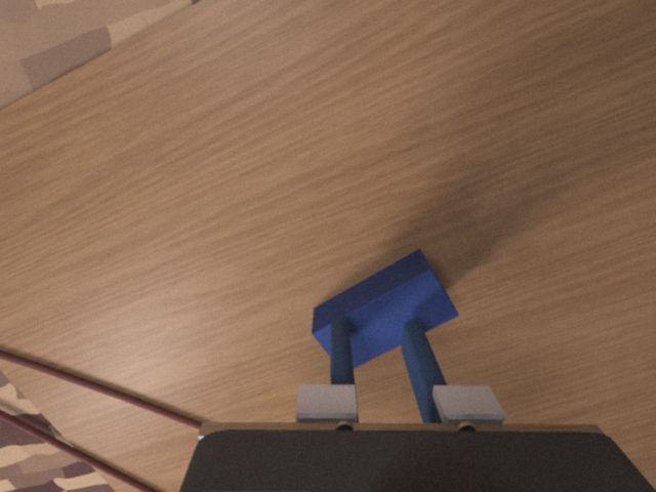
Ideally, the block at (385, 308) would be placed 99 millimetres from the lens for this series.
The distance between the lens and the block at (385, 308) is 169 millimetres.
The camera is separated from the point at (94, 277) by 191 millimetres.
